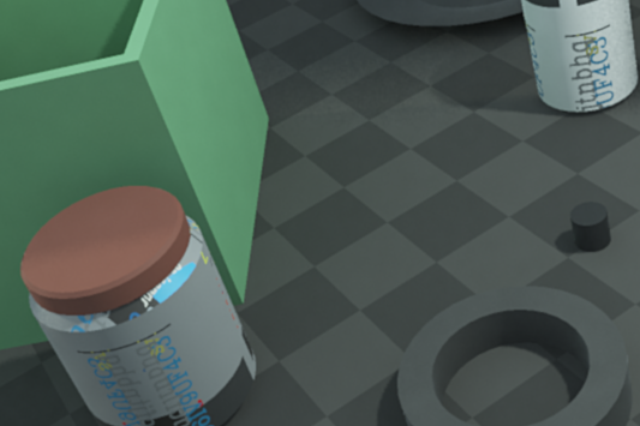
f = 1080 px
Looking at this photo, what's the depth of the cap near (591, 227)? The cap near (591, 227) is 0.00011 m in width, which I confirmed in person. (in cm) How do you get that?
0.00011 m can't be right, so I'll go by the picture.
Real size ~ 1.9 cm
Edge pixels: (573, 229), (608, 224)
Size in pixels = sqrt((608 - 573)**2 + (229 - 224)**2) = 35 px
Distance from the camera = focal length * real size / size in pixels = 1080 * 1.9 / 35 = 58.6 cm
